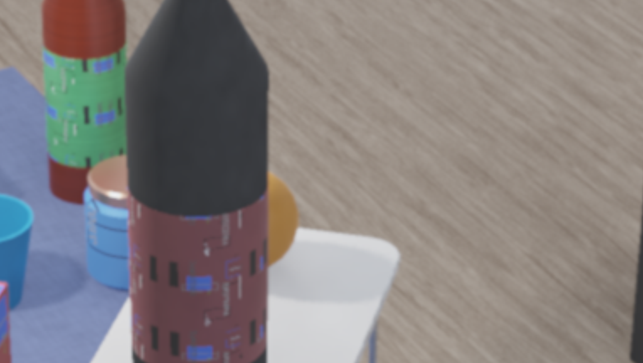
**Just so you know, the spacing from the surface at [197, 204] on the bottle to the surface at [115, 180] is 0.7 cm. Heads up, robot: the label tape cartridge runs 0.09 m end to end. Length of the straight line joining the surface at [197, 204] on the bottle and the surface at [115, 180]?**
About 0.7 m, going by the photo. Is 0.7 cm a typo?

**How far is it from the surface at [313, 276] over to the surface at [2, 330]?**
0.28 m.

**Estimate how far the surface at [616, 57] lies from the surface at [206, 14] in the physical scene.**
2.68 m.

